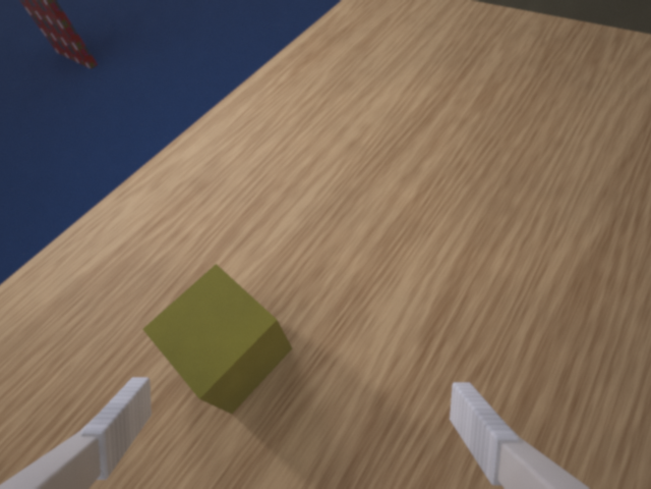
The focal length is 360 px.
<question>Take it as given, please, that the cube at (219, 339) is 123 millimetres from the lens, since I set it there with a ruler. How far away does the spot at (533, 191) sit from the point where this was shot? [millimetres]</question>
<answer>189</answer>
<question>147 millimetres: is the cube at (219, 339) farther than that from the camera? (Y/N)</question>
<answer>N</answer>
